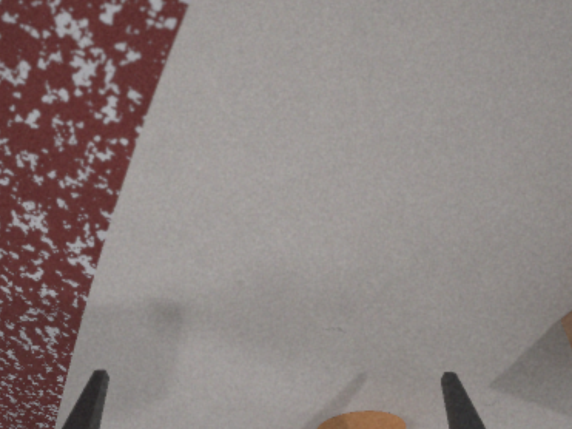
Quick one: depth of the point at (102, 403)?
approx. 10.3 centimetres
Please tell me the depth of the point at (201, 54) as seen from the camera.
approx. 8.5 centimetres
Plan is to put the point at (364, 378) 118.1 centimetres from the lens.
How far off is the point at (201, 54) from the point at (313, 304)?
approx. 6.9 centimetres
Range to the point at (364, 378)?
approx. 14.9 centimetres
